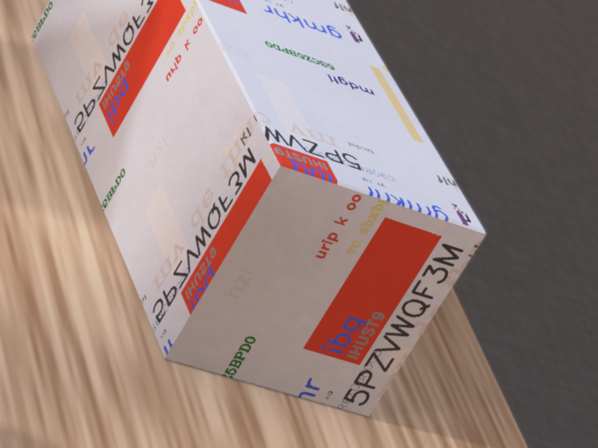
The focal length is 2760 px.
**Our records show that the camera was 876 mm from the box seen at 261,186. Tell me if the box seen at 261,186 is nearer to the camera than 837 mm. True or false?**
False.

